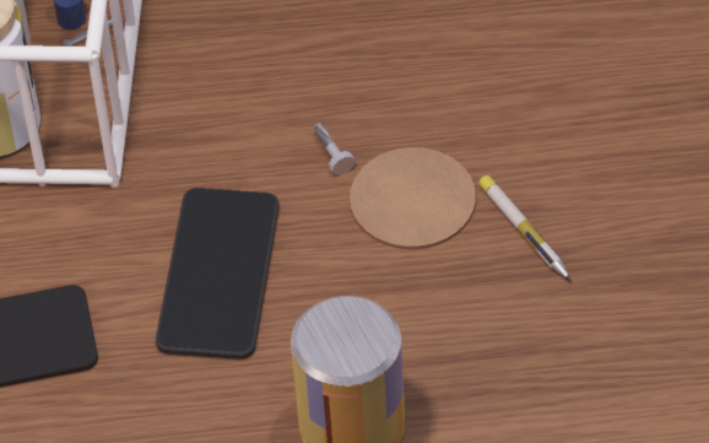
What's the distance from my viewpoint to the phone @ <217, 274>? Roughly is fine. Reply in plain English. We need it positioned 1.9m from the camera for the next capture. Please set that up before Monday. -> Looks like 2.1m.
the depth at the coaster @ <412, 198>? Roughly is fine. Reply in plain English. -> Looks like 2.2m.
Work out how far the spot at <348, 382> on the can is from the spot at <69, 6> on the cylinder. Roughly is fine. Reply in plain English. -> It's about 0.5m.
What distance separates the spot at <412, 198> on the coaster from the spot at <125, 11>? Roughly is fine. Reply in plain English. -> ~0.3m
